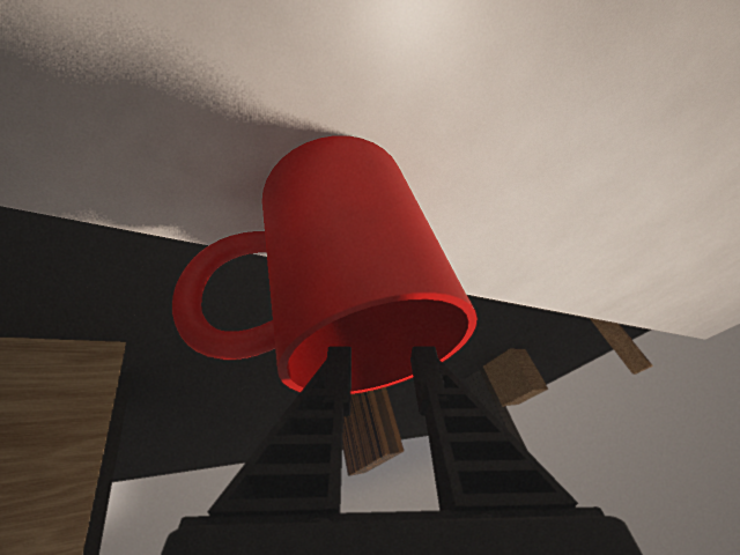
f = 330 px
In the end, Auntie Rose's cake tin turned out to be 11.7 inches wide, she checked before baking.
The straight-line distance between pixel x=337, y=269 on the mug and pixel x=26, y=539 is 64.8 inches.
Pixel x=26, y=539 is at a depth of 41.1 inches.
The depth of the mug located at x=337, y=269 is 3.9 inches.
